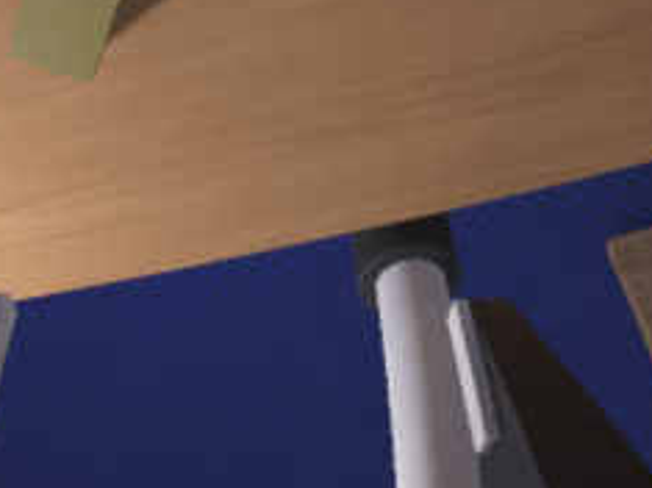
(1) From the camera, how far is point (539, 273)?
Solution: 169.3 cm.
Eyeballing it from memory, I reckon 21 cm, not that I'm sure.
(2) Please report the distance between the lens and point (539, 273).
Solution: 169.3 cm.
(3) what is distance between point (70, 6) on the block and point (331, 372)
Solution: 161.2 cm.
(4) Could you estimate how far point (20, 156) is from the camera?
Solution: 51.8 cm.
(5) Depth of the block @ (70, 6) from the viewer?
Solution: 38 cm.
